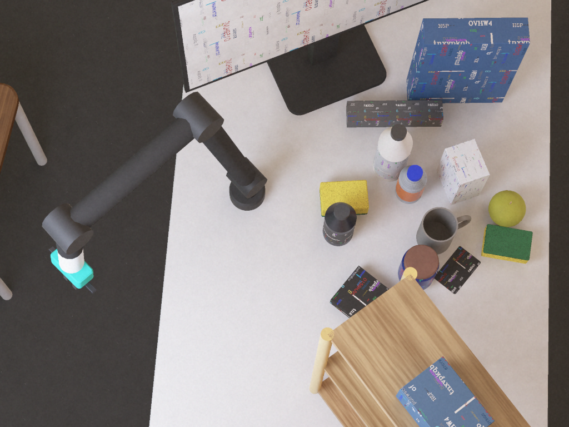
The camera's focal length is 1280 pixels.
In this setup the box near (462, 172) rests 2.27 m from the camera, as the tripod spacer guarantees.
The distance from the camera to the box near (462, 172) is 2.27 m.
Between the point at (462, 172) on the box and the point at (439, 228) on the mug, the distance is 0.14 m.
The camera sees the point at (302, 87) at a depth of 2.43 m.
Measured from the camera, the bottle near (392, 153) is 2.26 m away.
